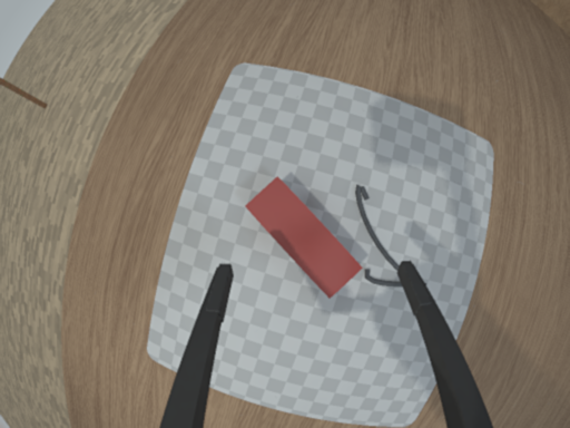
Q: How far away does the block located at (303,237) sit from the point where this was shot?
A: approximately 0.182 meters
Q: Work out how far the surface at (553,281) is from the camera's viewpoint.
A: approximately 0.181 meters
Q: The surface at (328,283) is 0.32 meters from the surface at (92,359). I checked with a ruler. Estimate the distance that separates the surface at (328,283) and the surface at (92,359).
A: 0.32 meters
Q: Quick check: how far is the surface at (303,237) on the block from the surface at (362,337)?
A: approximately 0.112 meters
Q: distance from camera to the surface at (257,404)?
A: approximately 0.198 meters
